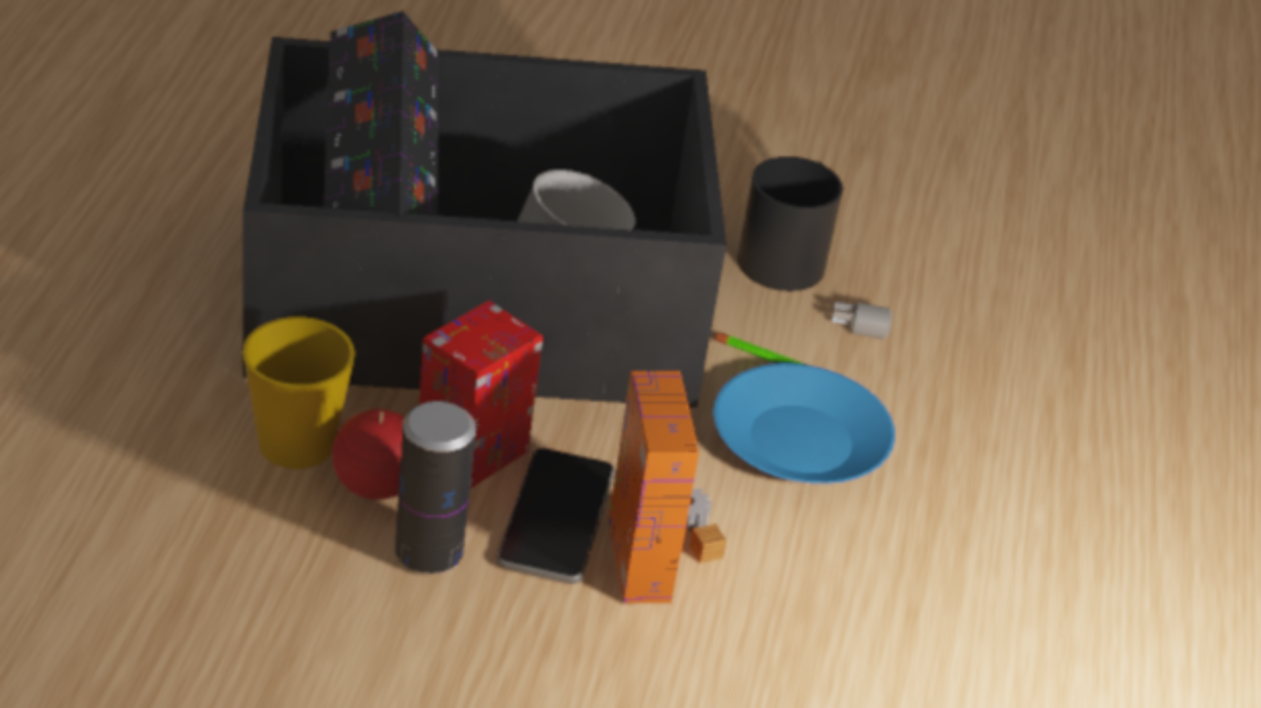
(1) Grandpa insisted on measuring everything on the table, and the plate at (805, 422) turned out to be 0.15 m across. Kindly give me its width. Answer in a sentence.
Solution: Measured across, the plate at (805, 422) comes to 0.15 m.
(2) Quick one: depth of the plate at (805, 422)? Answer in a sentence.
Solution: The plate at (805, 422) is at a depth of 1.86 m.
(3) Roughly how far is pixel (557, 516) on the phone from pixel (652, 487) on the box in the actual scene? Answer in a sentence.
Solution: From pixel (557, 516) on the phone to pixel (652, 487) on the box it is 0.15 m.
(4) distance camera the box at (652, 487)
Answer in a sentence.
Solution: The box at (652, 487) is at a depth of 1.6 m.
